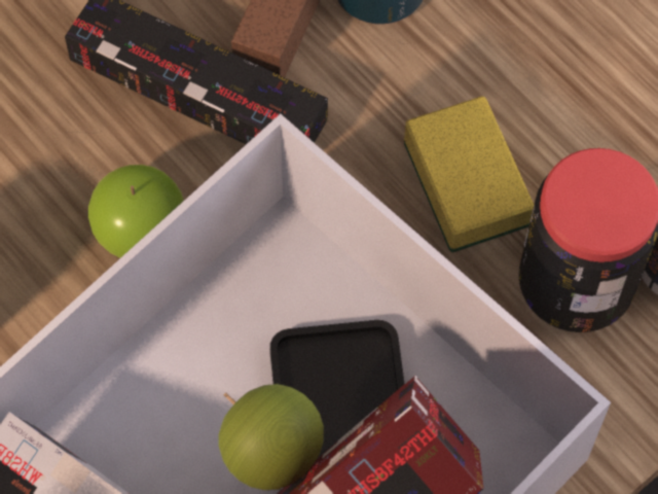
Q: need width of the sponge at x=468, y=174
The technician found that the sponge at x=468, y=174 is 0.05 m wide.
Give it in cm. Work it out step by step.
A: Real size = 5.0 cm (given)
Answer: 5.0 cm
